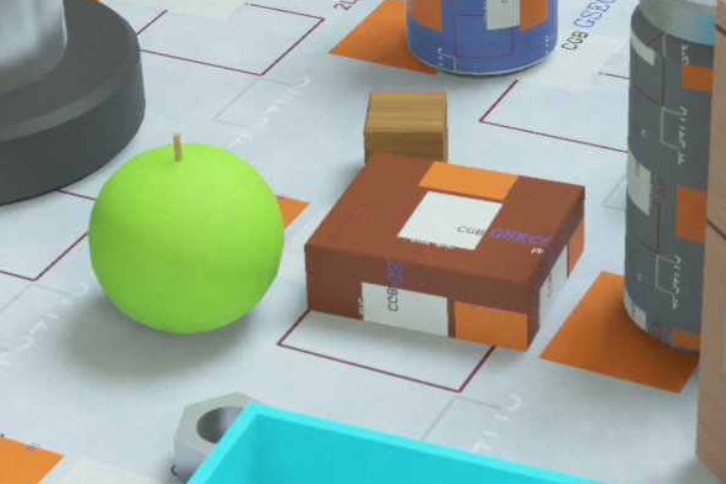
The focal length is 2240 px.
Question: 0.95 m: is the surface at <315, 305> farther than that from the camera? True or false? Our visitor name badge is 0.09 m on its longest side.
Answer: False.

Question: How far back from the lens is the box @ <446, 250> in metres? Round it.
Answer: About 0.79 m.

